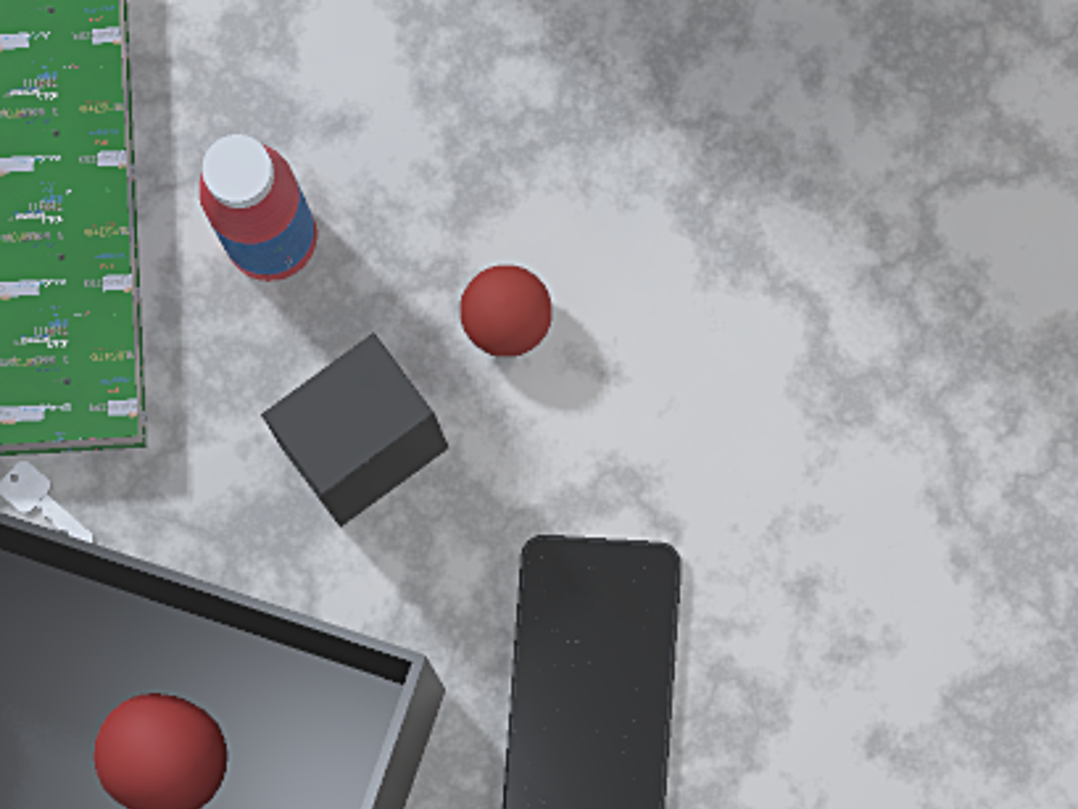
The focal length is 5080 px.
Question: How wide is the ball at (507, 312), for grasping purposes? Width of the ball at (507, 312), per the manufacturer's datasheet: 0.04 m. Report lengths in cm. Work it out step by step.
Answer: Physical span: about 4.0 cm (as stated)
So the width is 4.0 cm.
